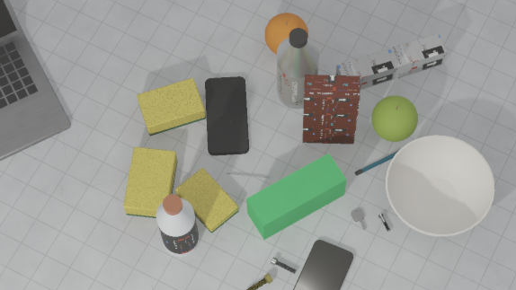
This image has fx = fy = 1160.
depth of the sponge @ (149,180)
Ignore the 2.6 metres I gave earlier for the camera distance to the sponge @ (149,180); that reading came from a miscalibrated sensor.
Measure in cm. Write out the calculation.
Real span ≈ 7.5 cm
Edges: (128, 179), (172, 186)
Apparent span = sqrt((172 - 128)^2 + (186 - 179)^2) = 45 px
Distance from the camera = focal length * real span / apparent span = 1160 * 7.5 / 45 = 193.3 cm
